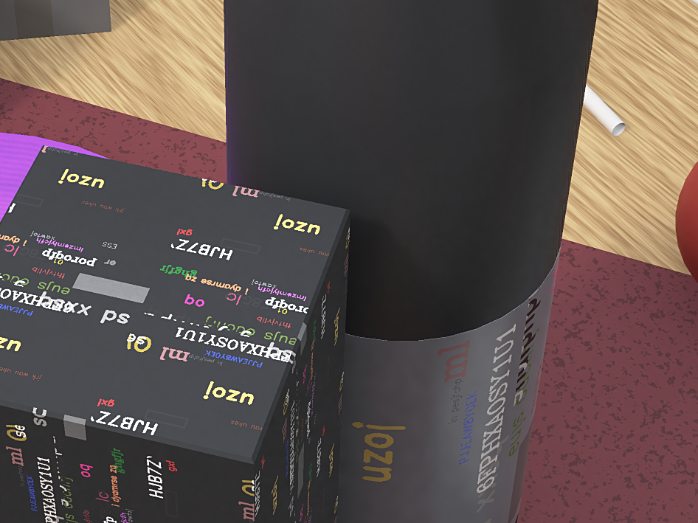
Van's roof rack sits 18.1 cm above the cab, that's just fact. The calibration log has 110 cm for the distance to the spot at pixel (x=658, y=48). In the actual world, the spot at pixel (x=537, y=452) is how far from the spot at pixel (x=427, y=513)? ~17.3 cm
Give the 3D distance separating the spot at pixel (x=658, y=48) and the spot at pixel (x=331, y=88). ~55.3 cm
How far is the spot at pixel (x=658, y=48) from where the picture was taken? 110 cm
